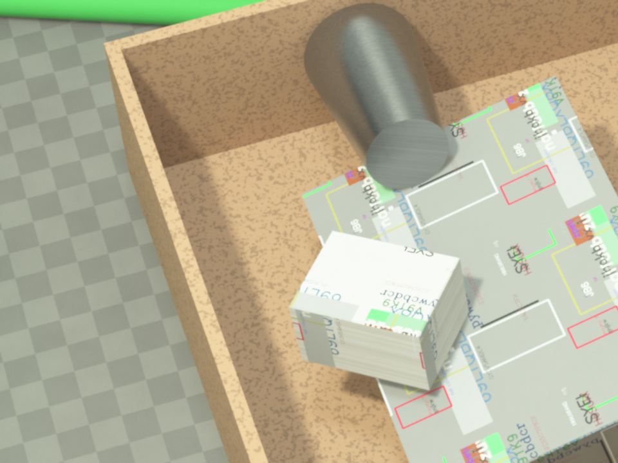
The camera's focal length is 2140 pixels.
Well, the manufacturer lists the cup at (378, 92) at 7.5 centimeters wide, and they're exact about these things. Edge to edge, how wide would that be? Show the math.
Physical size ~ 7.5 cm (as stated)
No estimate is needed, so the answer is 7.5 cm.
